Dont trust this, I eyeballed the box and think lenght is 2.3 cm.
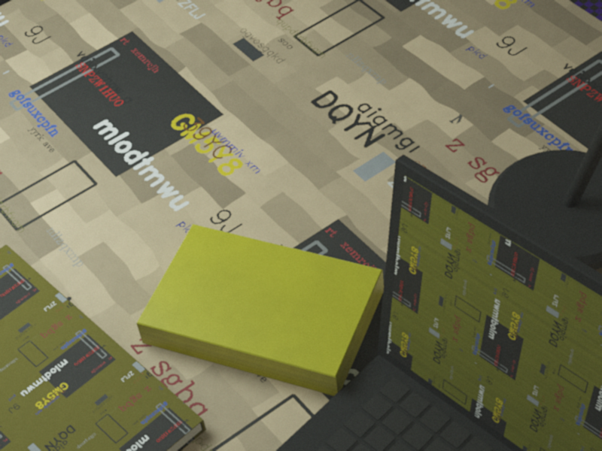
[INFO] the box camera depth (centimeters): 97.6
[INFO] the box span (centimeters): 16.5
